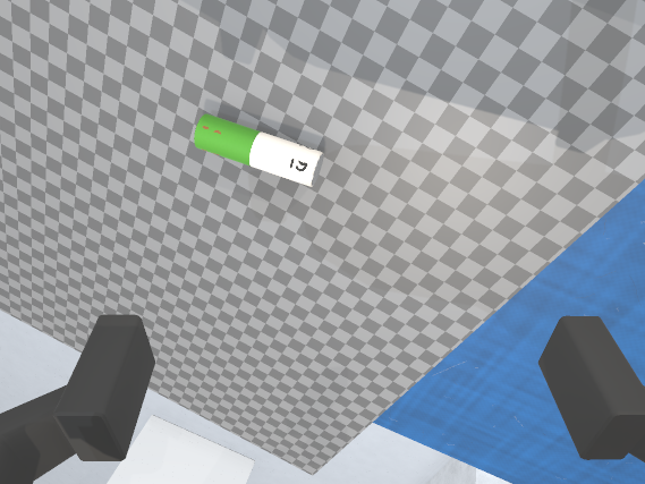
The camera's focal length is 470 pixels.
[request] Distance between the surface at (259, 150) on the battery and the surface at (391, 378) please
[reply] roughly 147 millimeters
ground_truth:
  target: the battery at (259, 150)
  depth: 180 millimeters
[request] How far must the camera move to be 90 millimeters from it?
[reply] That comes to 90 millimeters.
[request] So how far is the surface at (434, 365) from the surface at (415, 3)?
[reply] I get 167 millimeters.
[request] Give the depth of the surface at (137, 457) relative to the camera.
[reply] It's 2176 millimeters away.
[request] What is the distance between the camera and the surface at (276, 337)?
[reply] That's 263 millimeters.
